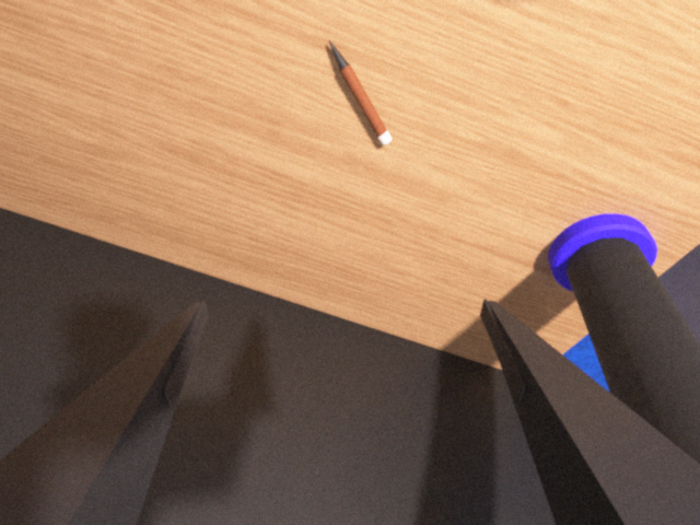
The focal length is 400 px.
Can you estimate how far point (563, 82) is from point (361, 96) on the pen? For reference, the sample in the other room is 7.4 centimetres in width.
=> 15.6 centimetres
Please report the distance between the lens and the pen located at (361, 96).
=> 32.8 centimetres
